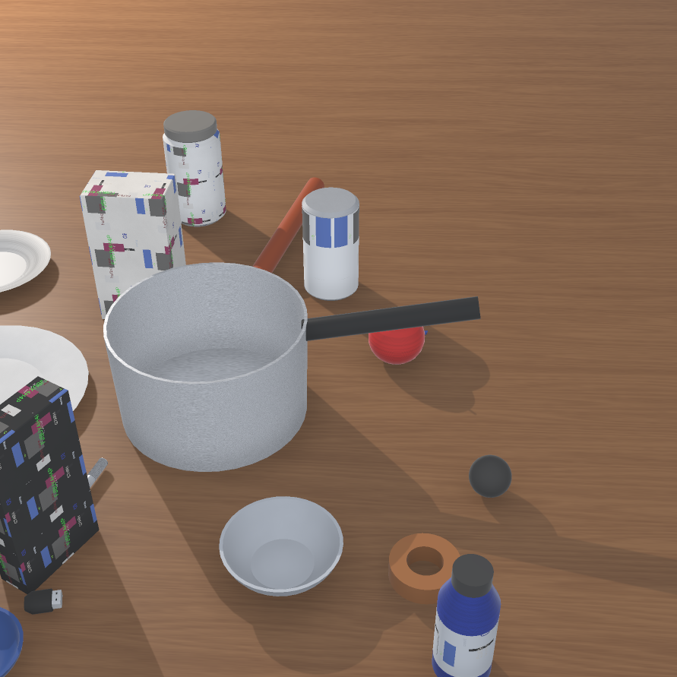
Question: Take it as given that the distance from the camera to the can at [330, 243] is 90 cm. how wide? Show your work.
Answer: Distance from the camera = 90.0 cm, as given
Edges: (303, 244), (358, 244)
Span in the image = 358 - 303 = 55 px
Focal length ≈ 1000 px
Real span = distance from the camera * span in the image / focal length = 90.0 * 55 / 1000 = 5.0 cm
